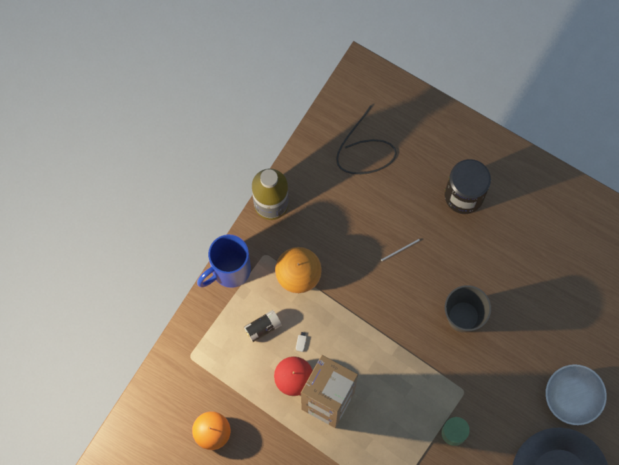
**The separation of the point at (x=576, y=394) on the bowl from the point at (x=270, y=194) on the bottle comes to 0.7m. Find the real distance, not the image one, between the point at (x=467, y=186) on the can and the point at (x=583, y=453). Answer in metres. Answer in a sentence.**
I get 0.6m.

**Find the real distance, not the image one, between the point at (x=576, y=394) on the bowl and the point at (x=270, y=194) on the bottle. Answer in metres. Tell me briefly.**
0.7m, going by the figure you gave.

